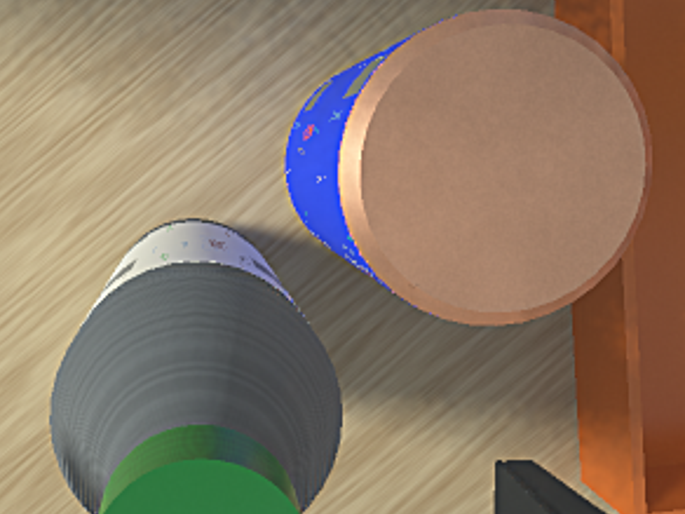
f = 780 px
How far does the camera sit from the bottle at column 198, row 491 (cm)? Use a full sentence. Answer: The range from the camera to the bottle at column 198, row 491 is 10.2 centimetres.
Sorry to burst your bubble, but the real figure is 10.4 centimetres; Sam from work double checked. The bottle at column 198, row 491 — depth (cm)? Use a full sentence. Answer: The distance between the lens and the bottle at column 198, row 491 is 10.4 centimetres.
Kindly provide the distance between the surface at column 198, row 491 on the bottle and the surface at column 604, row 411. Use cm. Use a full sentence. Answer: The surface at column 198, row 491 on the bottle and the surface at column 604, row 411 are 23.5 centimetres apart.
